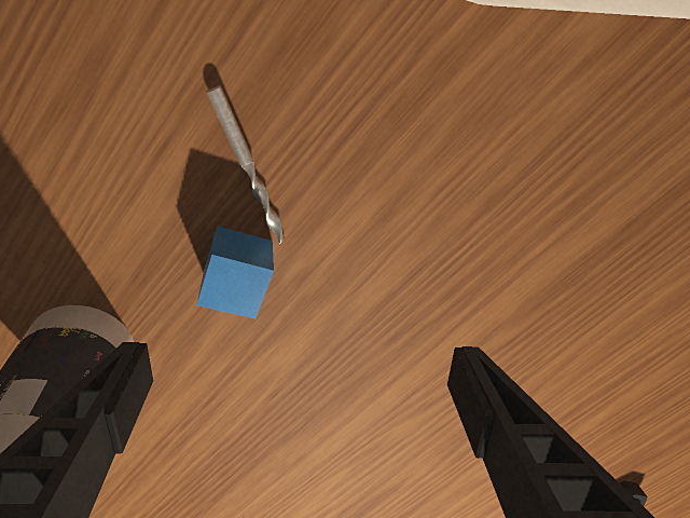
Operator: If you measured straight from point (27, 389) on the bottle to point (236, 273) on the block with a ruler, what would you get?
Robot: ~8.3 centimetres
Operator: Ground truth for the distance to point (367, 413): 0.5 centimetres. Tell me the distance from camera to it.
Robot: It looks closer to 25.7 centimetres, so I'd double-check that 0.5 centimetres.
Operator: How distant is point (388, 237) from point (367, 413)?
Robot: ~11 centimetres
